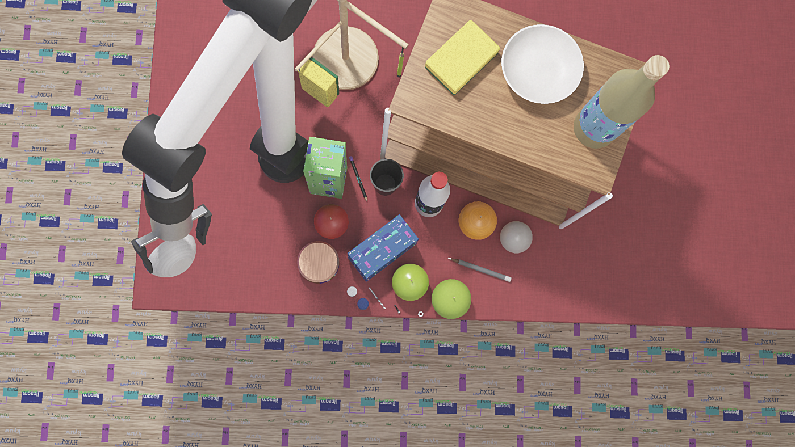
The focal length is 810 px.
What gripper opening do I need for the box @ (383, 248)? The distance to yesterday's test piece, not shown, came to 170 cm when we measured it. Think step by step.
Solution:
Distance ≈ 161.1 cm
Edge pixels: (373, 234), (393, 261)
Size in the image = √((393 − 373)² + (261 − 234)²) = 34 px
Actual size = distance × size in the image / focal length = 161.1 × 34 / 810 = 6.8 cm
